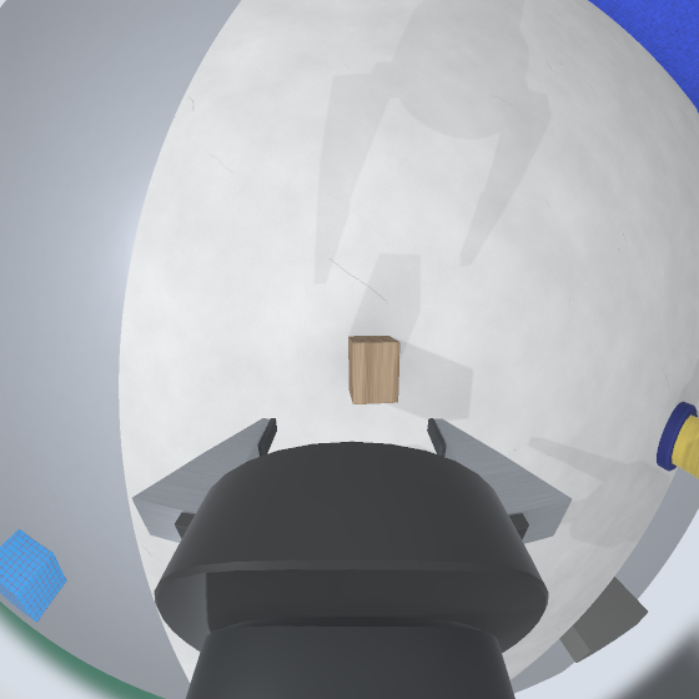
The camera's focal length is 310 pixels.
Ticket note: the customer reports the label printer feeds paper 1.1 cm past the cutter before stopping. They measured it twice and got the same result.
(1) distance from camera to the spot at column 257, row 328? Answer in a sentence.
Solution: The camera sees the spot at column 257, row 328 at a depth of 17 cm.
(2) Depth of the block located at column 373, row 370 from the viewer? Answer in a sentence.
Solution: Along the camera's viewing axis, the block located at column 373, row 370 is 15 cm out.
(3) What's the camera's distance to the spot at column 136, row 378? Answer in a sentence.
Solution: The distance from the camera to the spot at column 136, row 378 is 16 cm.
